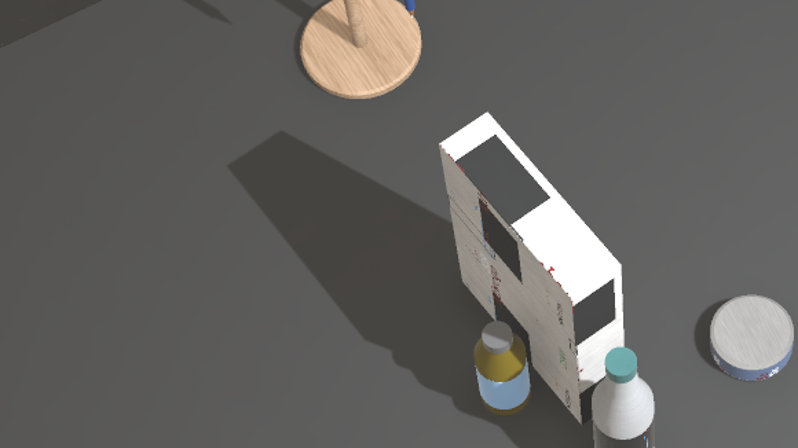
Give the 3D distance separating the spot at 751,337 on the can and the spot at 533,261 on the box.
32 centimeters

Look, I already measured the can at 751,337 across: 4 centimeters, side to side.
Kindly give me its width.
4 centimeters

